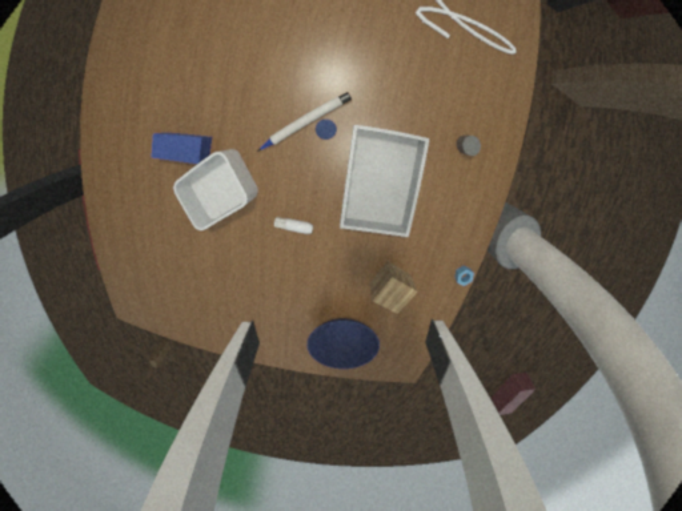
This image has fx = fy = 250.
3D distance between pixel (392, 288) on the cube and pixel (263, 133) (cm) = 25.7
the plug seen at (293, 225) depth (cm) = 32.2
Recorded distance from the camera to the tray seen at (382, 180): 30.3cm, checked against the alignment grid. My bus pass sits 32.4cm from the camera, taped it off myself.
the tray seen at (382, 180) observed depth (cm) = 30.3
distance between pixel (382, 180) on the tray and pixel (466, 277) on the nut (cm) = 20.2
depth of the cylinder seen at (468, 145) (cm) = 26
